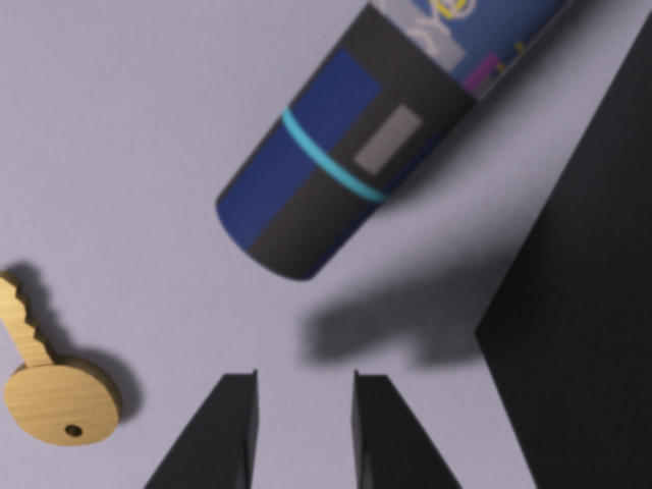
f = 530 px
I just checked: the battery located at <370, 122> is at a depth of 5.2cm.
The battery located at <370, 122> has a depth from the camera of 5.2cm.
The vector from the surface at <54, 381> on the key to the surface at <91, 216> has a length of 3cm.
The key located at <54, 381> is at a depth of 8.4cm.
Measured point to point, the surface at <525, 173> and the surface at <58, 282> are 6.8cm apart.
